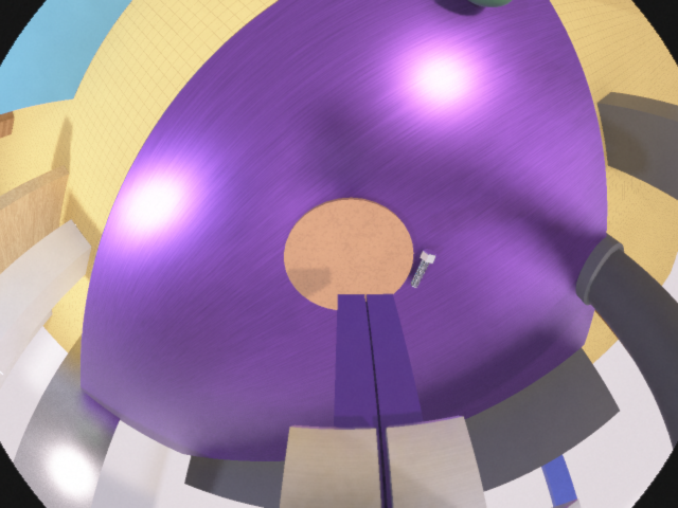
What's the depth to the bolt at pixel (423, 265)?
~156 millimetres
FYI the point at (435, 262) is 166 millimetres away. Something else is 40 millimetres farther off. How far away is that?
206 millimetres
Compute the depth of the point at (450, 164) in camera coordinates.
~130 millimetres
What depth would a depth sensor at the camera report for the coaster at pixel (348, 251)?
~155 millimetres
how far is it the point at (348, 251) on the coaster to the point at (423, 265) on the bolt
~53 millimetres
